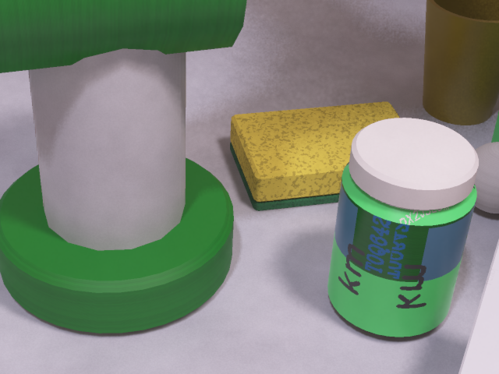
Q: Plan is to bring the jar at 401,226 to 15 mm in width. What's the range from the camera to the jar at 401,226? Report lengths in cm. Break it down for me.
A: Physical size: about 6.2 cm
Edge pixels: (337, 211), (465, 242)
Apparent size = sqrt((465 - 337)^2 + (242 - 211)^2) = 132 px
Focal length: about 900 px
Depth = focal length * physical size / apparent size = 900 * 6.2 / 132 = 42.3 cm
